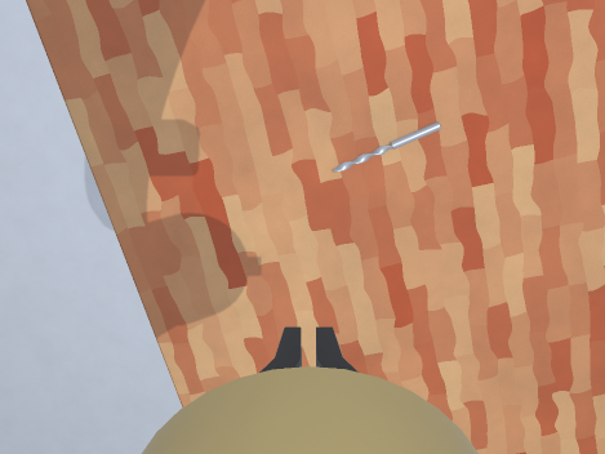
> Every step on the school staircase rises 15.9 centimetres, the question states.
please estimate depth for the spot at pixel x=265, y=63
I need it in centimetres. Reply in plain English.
Somewhere near 32.1 cm.
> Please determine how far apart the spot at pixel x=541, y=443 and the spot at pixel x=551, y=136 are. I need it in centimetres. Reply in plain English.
Straight line: 25.7 cm.
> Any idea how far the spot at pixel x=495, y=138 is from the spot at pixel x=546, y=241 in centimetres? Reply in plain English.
About 8.7 cm apart.
